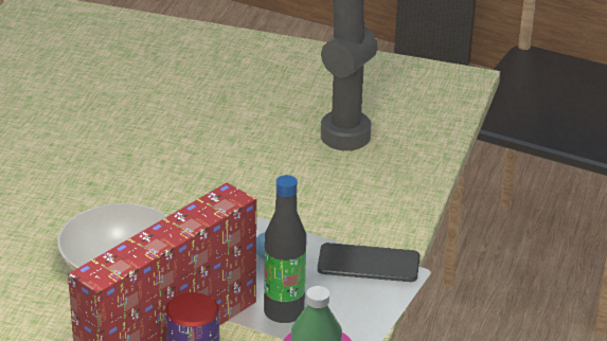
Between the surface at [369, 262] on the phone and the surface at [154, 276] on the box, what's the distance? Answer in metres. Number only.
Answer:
0.42
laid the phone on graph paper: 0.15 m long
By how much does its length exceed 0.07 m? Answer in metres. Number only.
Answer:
0.08
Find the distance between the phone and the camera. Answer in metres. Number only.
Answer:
2.47
